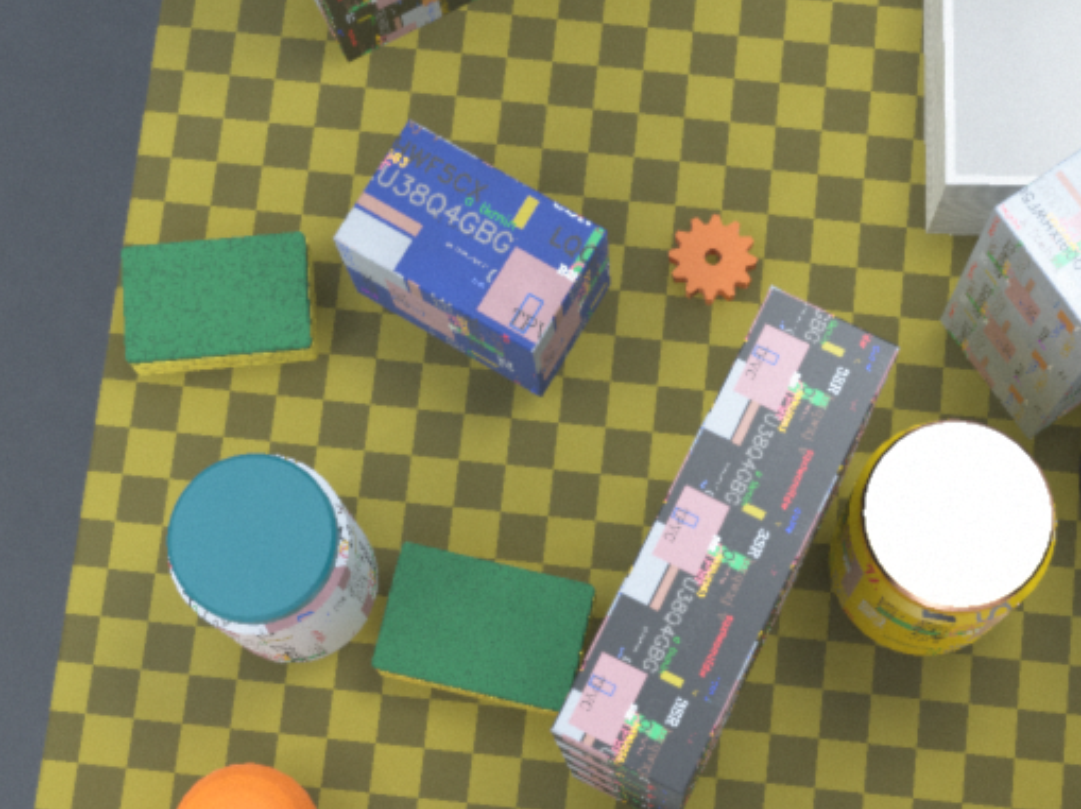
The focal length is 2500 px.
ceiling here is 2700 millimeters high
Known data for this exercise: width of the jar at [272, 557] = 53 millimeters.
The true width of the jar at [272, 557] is 53 millimeters.
